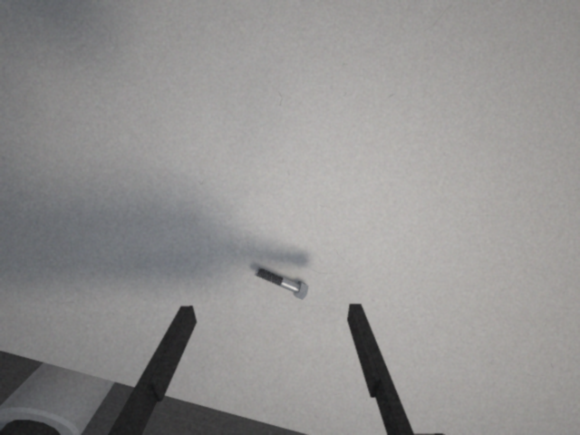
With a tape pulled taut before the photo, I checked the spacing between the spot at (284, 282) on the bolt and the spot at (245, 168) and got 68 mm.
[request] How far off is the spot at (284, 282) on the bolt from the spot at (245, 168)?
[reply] 68 mm
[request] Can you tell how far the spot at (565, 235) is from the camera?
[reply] Depth: 124 mm.
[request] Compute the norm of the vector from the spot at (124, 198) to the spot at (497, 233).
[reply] I get 203 mm.
